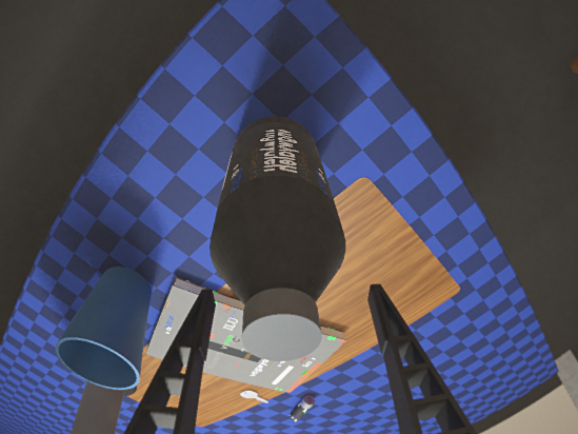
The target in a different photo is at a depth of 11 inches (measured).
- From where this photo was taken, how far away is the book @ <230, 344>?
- Approximately 14.6 inches.
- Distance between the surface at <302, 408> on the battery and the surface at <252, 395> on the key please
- Roughly 3.1 inches.
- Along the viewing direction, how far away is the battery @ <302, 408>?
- Its depth is about 18.4 inches.
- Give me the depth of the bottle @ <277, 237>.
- Depth: 5.5 inches.
